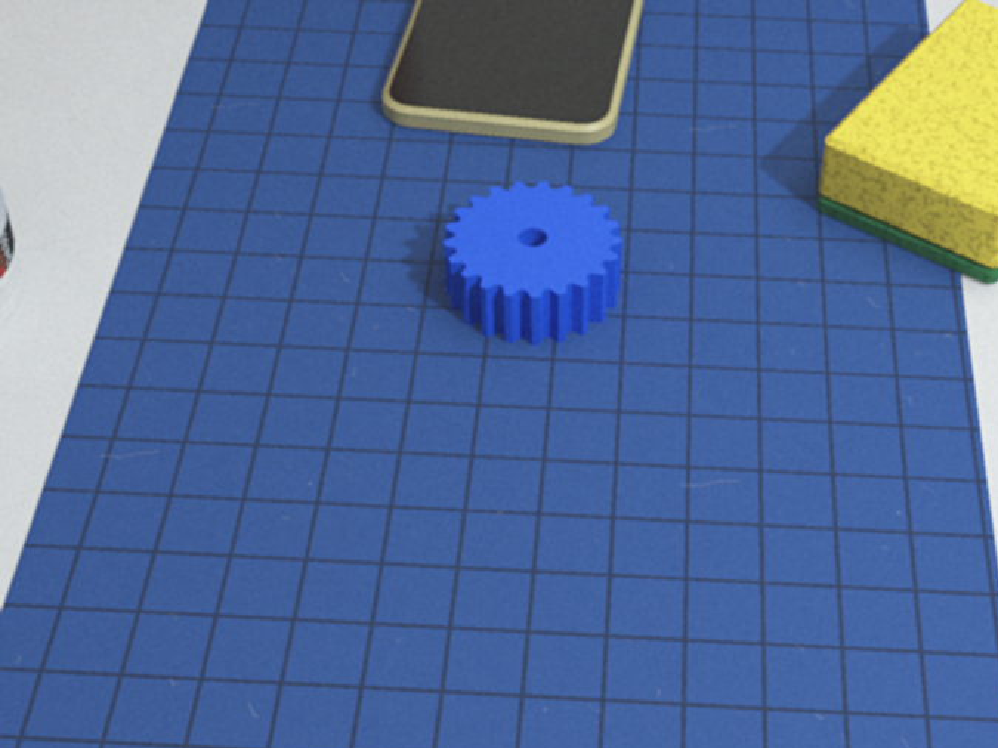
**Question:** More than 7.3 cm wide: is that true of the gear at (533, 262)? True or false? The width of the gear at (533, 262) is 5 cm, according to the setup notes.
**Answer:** False

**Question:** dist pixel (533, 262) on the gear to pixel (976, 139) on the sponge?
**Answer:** Straight line: 14.1 cm.

